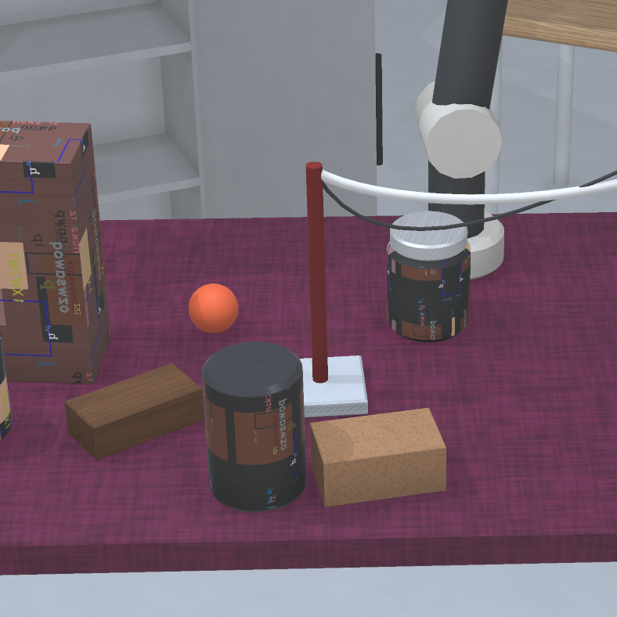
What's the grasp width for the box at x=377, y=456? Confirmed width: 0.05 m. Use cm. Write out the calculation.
Actual size ≈ 5.0 cm (from the question)
No estimate is needed, so the answer is 5.0 cm.
